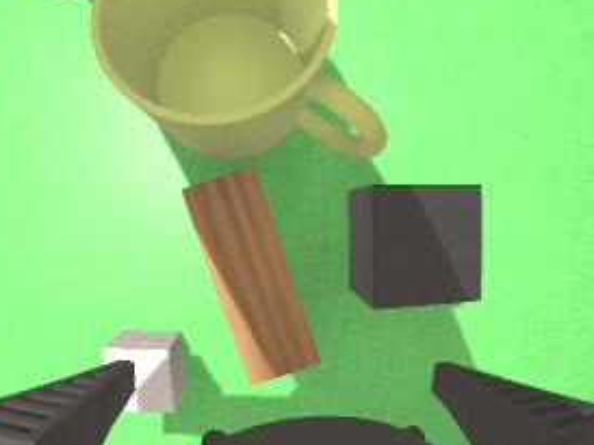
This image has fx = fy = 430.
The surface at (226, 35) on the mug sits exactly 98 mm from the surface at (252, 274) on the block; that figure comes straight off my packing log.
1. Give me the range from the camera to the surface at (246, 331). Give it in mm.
141 mm
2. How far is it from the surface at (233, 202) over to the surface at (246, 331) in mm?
43 mm
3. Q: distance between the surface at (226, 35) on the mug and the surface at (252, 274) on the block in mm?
98 mm
